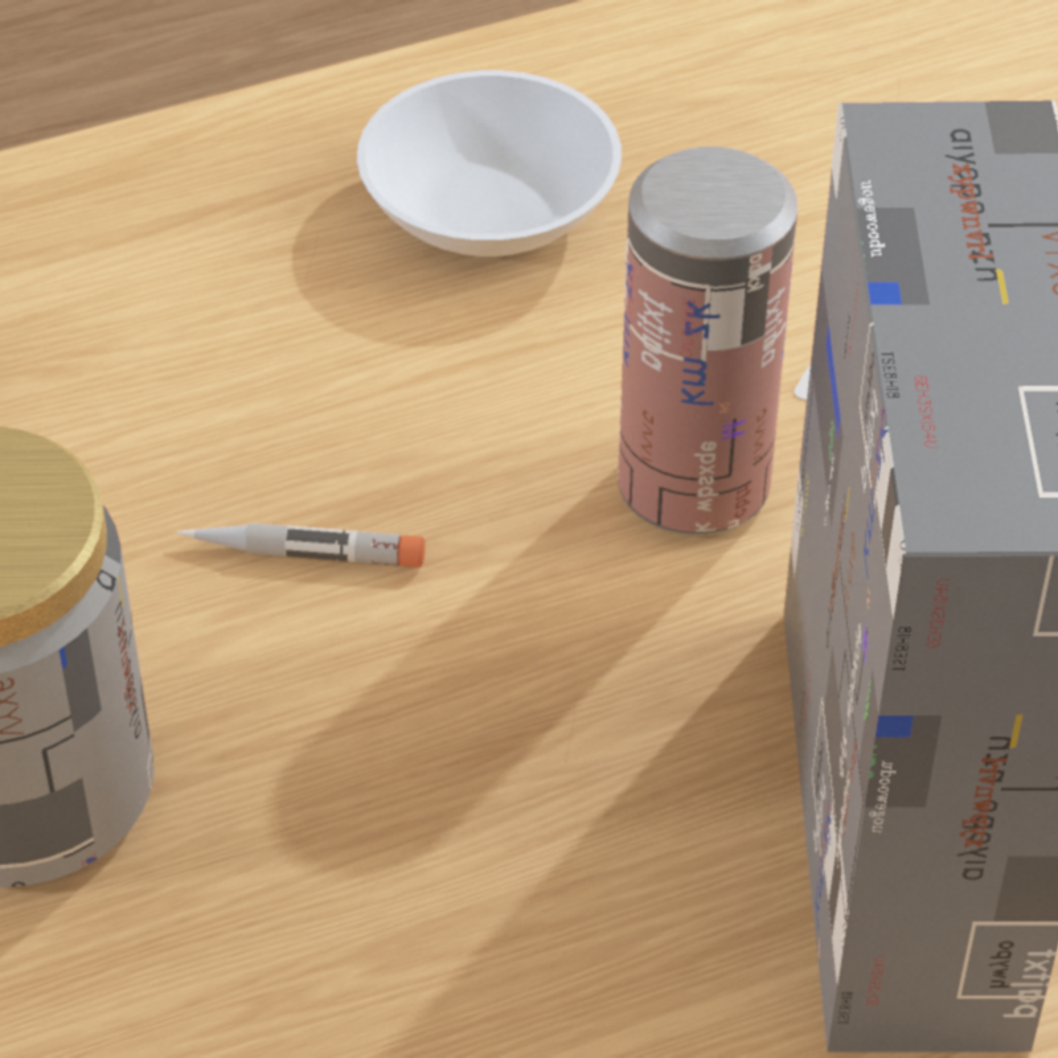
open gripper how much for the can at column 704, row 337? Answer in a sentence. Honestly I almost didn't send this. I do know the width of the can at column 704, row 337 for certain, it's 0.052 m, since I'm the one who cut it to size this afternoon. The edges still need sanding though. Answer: The can at column 704, row 337 has a width of 0.052 m.
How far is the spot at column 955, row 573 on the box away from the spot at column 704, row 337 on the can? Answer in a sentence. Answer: In the real scene, the spot at column 955, row 573 on the box and the spot at column 704, row 337 on the can are separated by 0.237 m, point to point.
